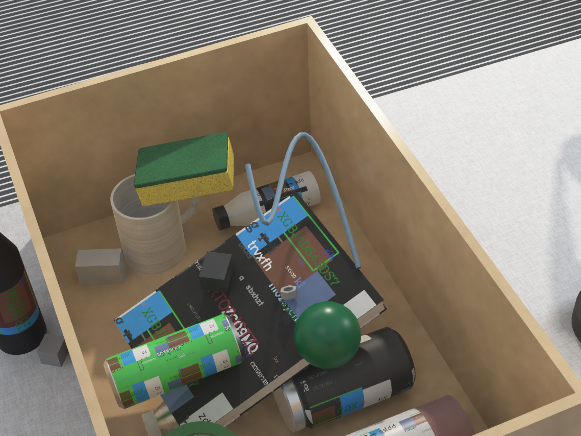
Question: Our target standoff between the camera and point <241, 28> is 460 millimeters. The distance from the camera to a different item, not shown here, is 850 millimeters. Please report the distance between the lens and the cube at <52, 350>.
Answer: 1154 millimeters

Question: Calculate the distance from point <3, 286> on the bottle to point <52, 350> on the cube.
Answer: 106 millimeters

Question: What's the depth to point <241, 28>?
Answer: 2578 millimeters

